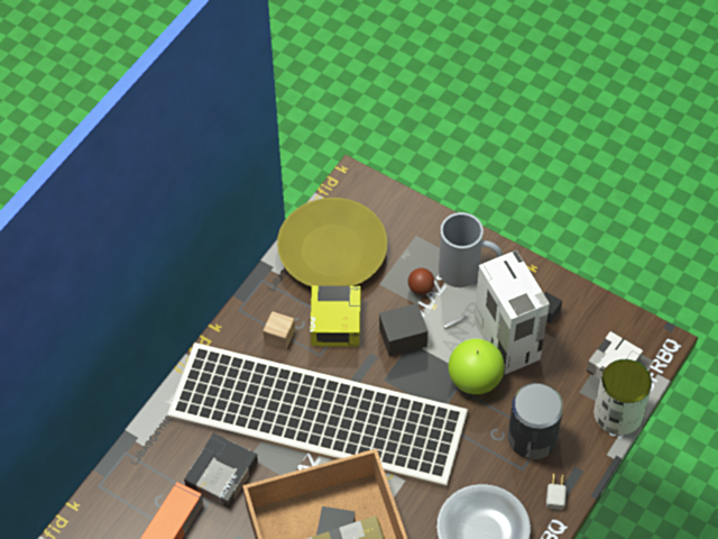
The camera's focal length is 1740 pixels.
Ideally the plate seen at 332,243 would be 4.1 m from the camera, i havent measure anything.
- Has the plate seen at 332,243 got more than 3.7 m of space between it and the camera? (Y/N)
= N.
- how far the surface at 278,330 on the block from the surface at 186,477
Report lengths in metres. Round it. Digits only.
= 0.3
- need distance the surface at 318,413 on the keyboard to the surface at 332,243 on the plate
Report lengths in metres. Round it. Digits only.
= 0.3
